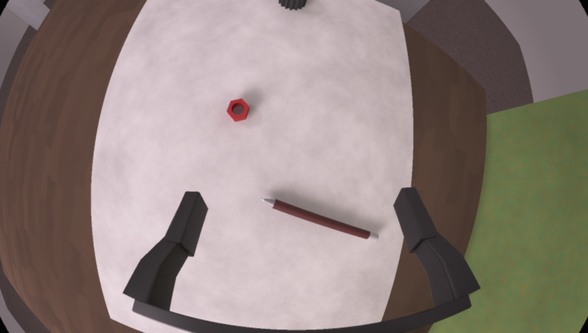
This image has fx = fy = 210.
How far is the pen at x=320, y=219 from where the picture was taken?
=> 194 millimeters
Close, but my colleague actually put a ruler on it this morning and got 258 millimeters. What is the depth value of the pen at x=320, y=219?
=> 258 millimeters
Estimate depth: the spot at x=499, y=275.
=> 281 millimeters
